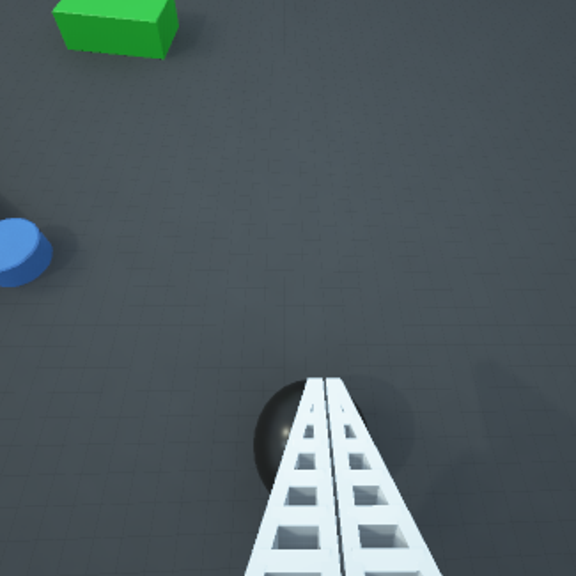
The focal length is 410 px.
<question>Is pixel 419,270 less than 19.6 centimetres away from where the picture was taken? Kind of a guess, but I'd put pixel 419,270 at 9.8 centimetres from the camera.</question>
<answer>no</answer>
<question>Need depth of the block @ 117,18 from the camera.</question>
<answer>34.3 centimetres</answer>
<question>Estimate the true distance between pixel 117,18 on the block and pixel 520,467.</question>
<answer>46.2 centimetres</answer>
